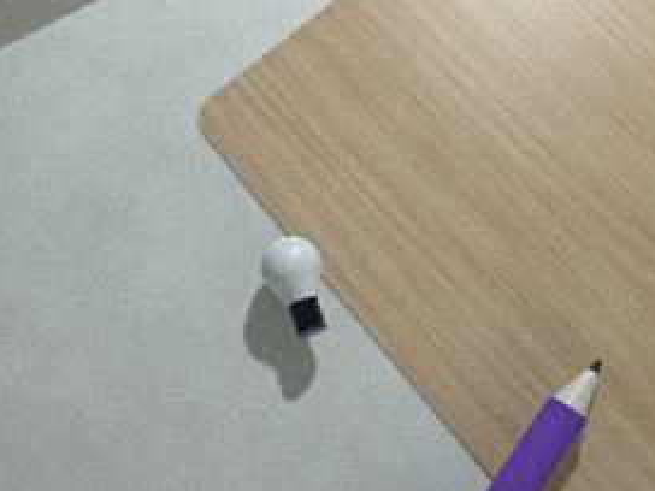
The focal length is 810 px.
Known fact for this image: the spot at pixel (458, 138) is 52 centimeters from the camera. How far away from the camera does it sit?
That's 52 centimeters.
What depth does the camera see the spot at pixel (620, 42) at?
That's 52.8 centimeters.
